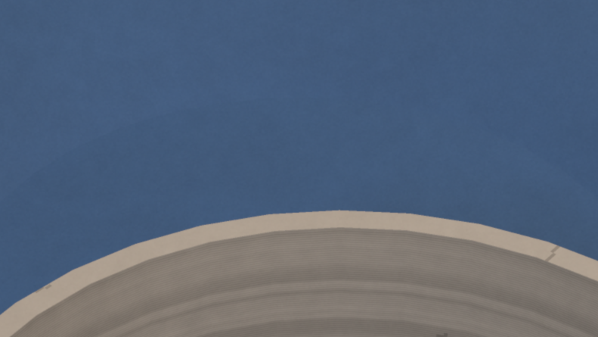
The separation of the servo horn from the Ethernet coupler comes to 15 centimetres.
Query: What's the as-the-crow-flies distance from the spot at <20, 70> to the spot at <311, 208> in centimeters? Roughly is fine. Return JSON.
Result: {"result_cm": 8}
